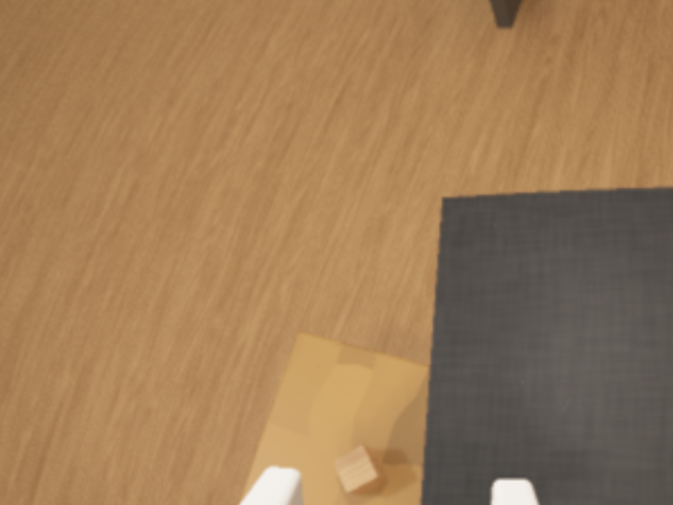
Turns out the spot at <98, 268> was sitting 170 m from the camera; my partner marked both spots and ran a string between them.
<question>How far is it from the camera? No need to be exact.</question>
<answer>That 170 m doesn't fit this picture. I'd estimate 170 cm.</answer>
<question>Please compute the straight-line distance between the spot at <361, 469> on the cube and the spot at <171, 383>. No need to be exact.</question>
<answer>Close to 110 cm.</answer>
